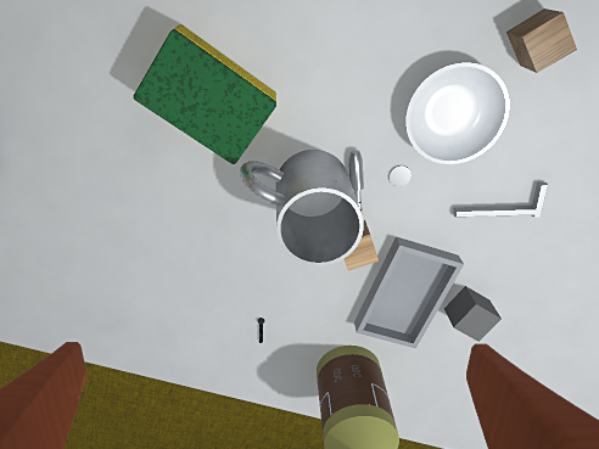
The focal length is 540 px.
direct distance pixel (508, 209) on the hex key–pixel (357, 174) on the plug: 14.4 centimetres
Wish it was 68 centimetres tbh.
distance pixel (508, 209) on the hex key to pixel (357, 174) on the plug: 14.4 centimetres
